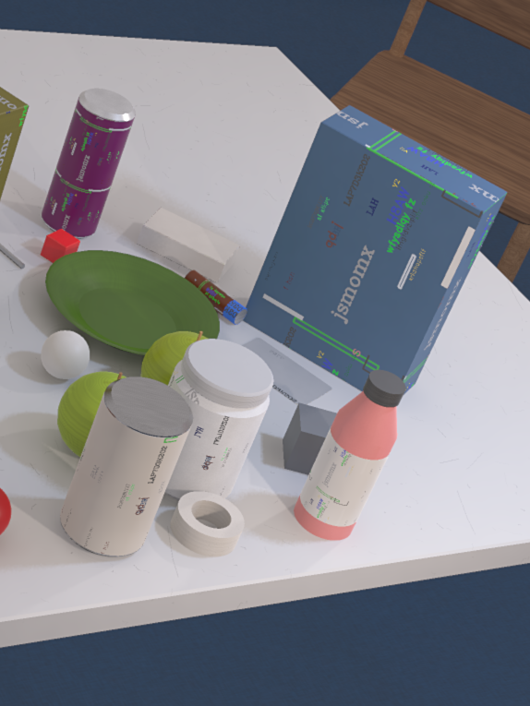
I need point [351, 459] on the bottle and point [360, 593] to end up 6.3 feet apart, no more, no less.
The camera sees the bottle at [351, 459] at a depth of 4.5 feet.
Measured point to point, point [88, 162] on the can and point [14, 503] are 1.3 feet apart.
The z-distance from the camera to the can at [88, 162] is 5.3 feet.
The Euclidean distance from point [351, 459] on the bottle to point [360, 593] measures 4.9 feet.
